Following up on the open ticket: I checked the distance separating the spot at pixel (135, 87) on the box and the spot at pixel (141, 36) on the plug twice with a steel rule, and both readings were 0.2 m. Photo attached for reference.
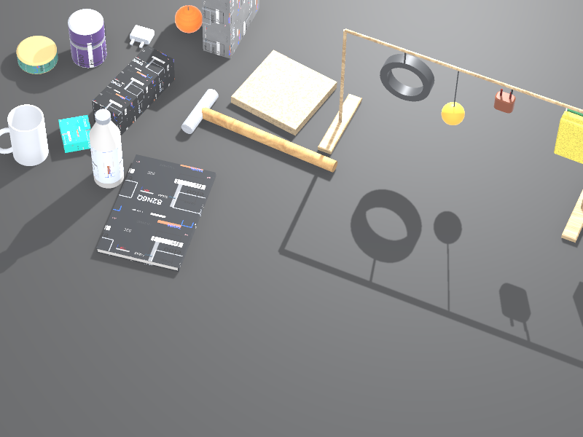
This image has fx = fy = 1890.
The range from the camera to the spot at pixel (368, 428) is 3.53 m.
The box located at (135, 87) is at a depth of 3.95 m.
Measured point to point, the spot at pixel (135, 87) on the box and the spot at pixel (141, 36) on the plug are 0.2 m apart.
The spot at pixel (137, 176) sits 3.87 m from the camera.
